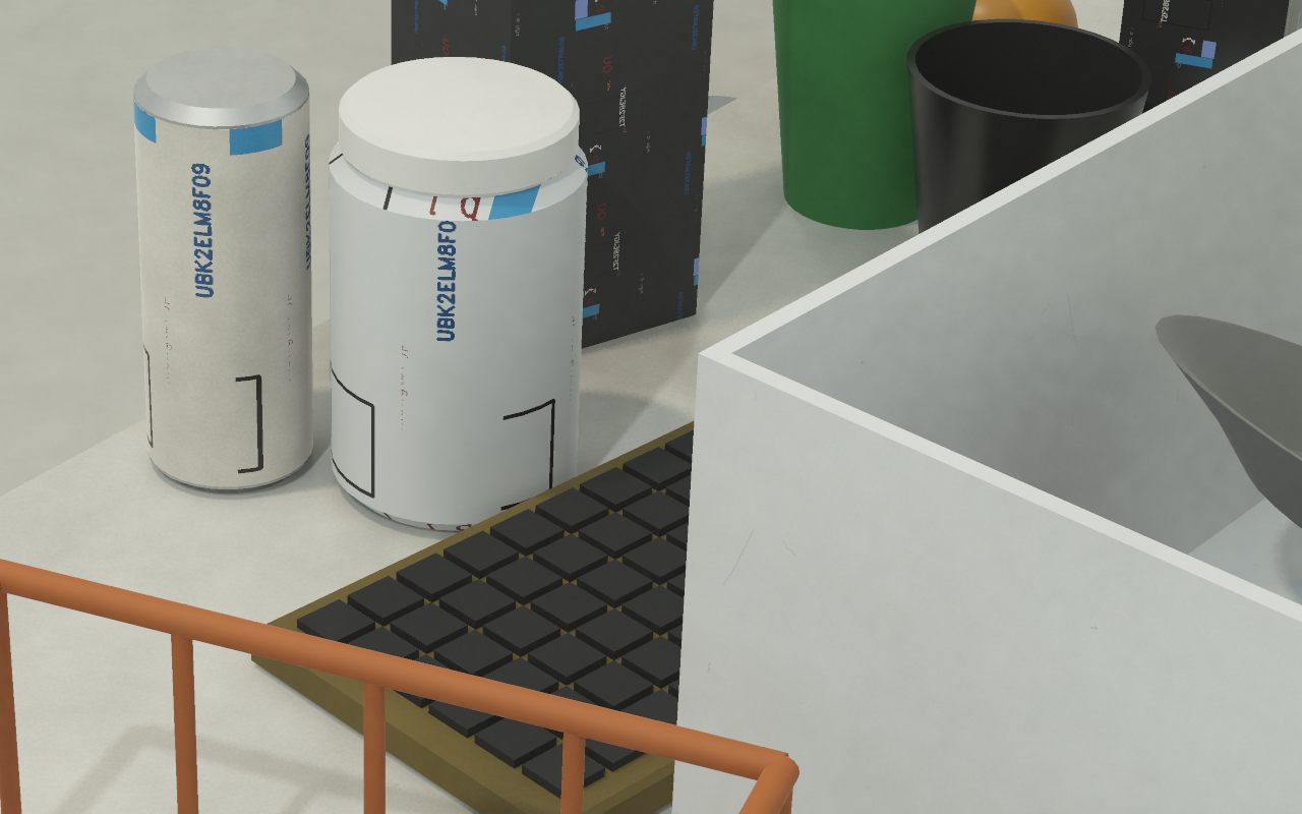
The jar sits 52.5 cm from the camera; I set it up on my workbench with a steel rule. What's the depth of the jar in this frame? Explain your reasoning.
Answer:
Distance = 52.5 cm, as given
Answer: 52.5 cm
